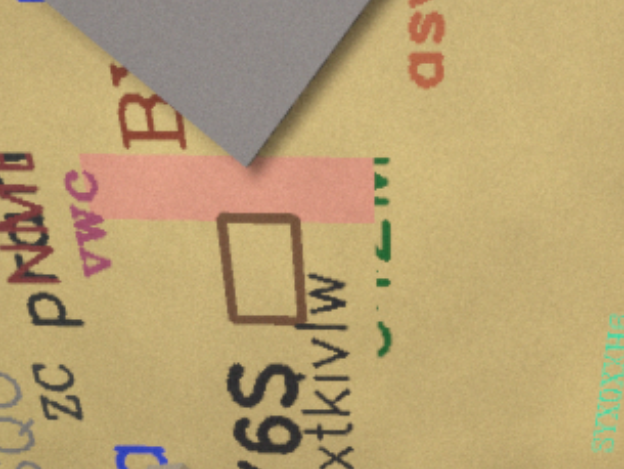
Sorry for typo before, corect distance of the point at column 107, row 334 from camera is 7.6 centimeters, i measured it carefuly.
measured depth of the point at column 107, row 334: 7.6 centimeters
